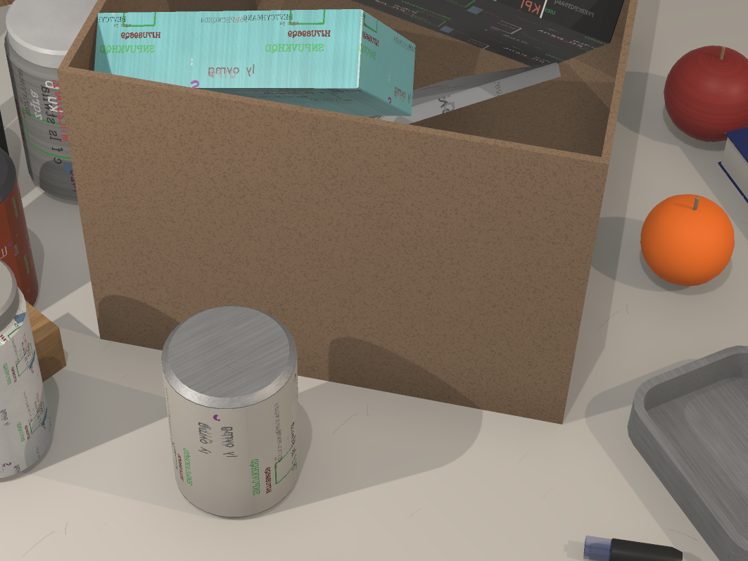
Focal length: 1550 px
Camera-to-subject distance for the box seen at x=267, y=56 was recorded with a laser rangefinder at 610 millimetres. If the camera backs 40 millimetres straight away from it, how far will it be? 650 millimetres
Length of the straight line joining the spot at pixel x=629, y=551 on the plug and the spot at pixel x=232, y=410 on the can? approximately 178 millimetres
